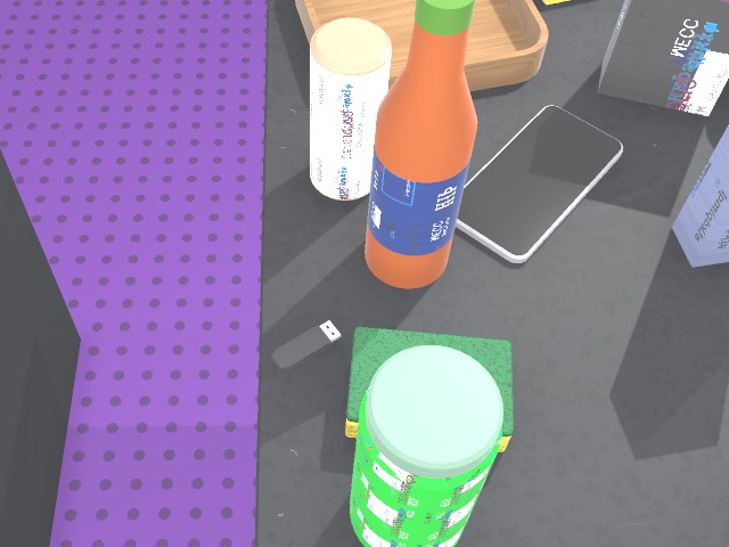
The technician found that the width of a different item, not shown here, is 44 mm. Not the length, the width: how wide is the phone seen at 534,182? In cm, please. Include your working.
Depth ~ 67.2 cm
Edge pixels: (500, 150), (569, 212)
Span in pixels = sqrt((569 - 500)**2 + (212 - 150)**2) = 93 px
Focal length ~ 890 px
Actual span = depth * span in pixels / focal length = 67.2 * 93 / 890 = 7.0 cm
